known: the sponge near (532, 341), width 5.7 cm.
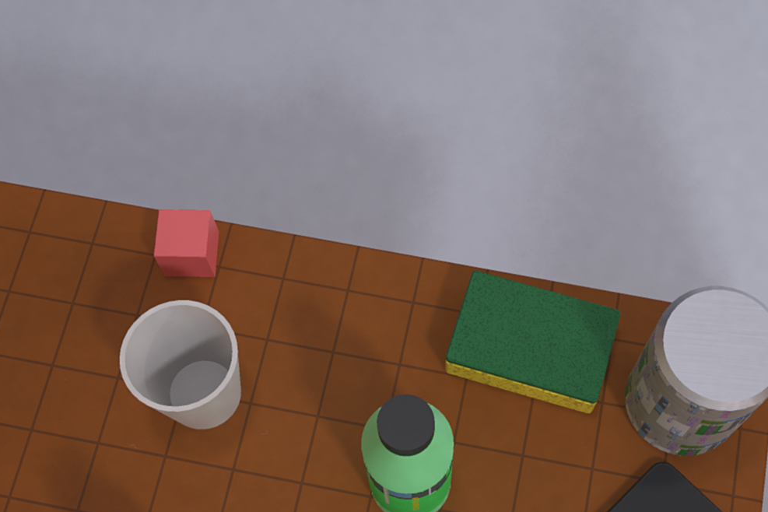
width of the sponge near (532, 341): 5.7 cm
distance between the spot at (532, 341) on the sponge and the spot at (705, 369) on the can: 10.6 cm
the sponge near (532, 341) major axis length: 8.2 cm
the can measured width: 6 cm
